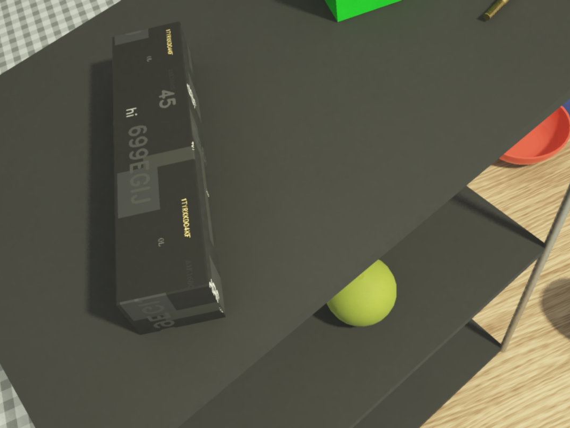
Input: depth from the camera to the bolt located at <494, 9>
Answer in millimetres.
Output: Roughly 388 mm.
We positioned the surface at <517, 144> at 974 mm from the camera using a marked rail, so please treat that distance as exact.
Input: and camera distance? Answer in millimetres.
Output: That's 974 mm.
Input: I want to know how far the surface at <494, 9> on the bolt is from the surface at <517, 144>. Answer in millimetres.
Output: I get 631 mm.
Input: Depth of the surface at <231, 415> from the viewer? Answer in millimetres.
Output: The camera is 535 mm from the surface at <231, 415>.
